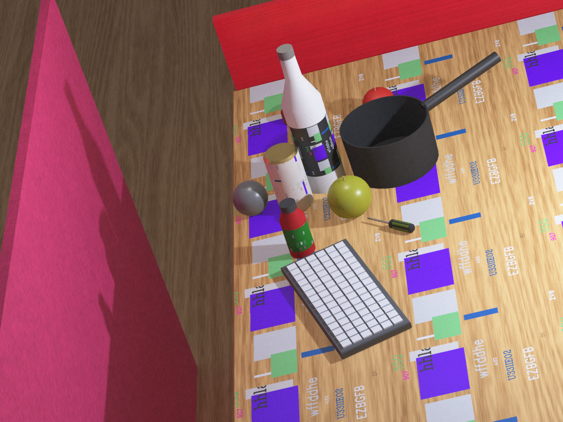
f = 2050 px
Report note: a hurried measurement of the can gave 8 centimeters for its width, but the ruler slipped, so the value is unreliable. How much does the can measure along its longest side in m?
approximately 0.12m
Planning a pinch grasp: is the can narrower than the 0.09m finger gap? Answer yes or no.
yes
